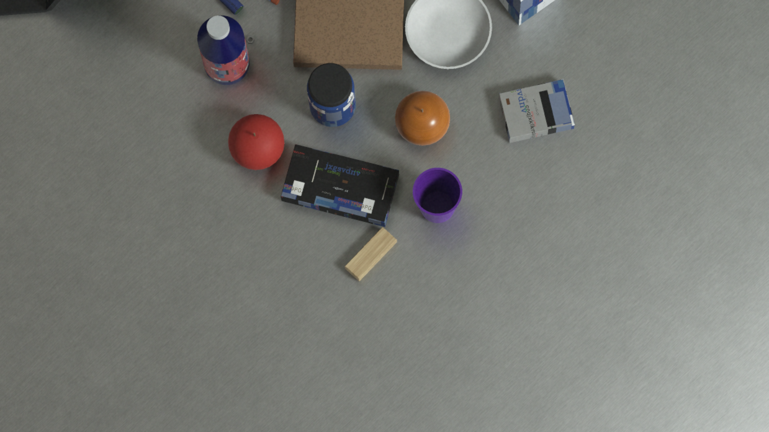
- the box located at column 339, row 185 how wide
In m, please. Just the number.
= 0.08
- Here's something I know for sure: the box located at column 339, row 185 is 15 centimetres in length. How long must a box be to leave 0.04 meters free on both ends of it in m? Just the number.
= 0.23
